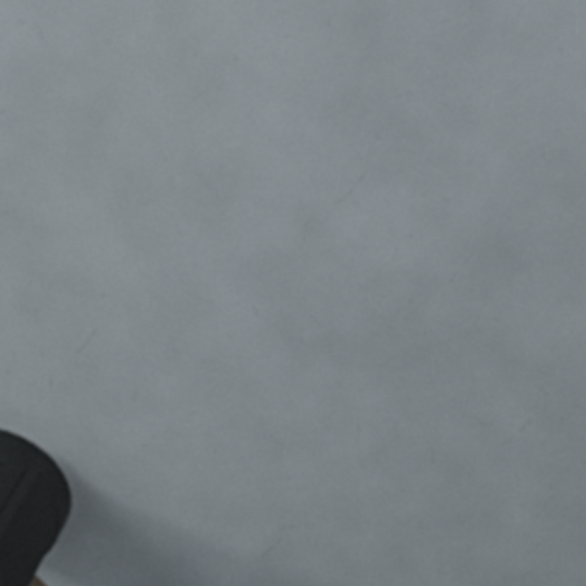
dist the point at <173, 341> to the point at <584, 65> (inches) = 9.7
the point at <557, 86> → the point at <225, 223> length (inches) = 6.7
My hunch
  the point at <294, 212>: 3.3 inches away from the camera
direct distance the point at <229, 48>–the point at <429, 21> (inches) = 3.5
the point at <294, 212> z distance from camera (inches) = 16.3
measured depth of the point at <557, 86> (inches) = 14.4
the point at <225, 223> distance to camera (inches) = 16.6
